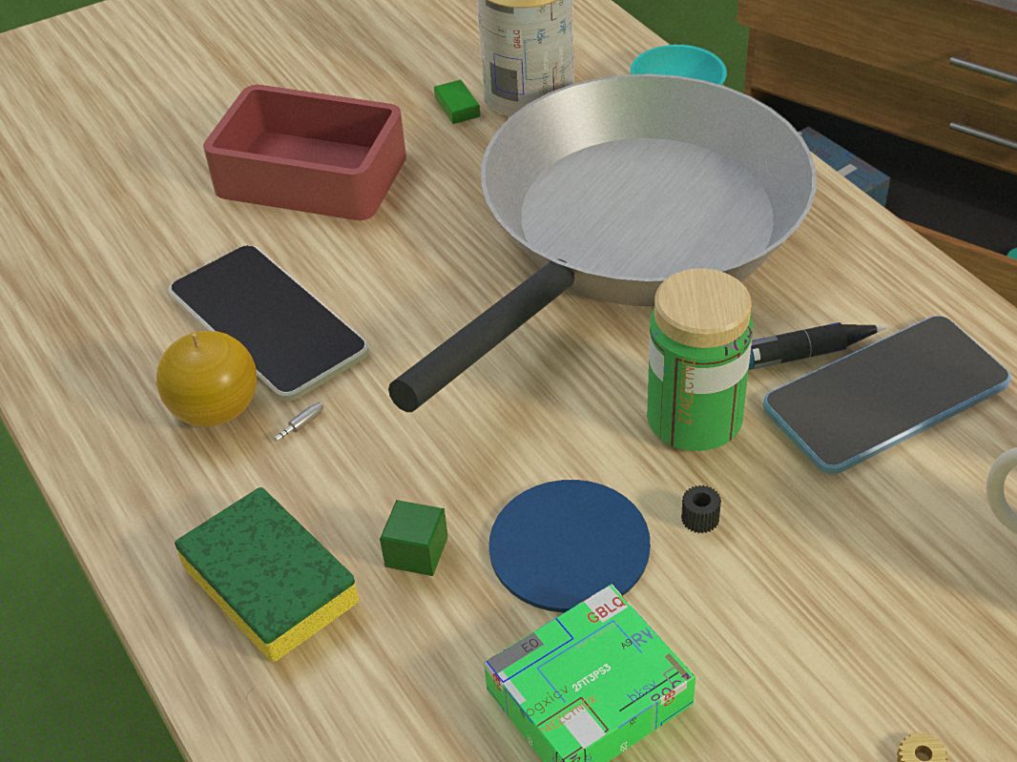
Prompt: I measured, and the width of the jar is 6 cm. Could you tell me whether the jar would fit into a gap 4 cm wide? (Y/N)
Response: N

